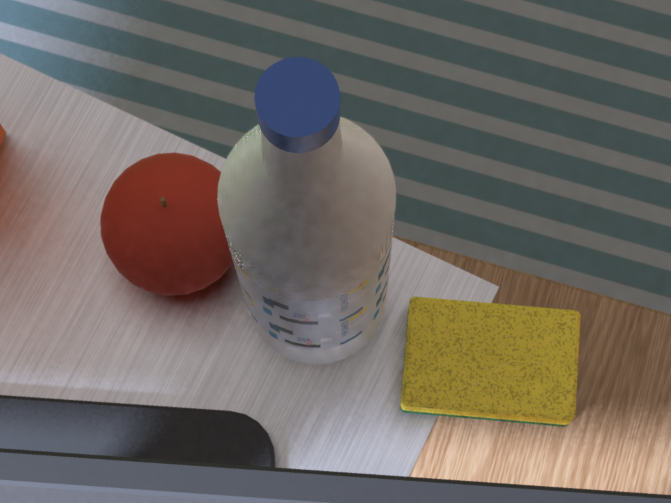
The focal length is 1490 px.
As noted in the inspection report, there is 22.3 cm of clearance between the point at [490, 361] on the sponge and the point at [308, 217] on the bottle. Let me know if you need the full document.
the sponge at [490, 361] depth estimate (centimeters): 79.1
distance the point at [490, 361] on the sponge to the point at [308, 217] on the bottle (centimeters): 22.3
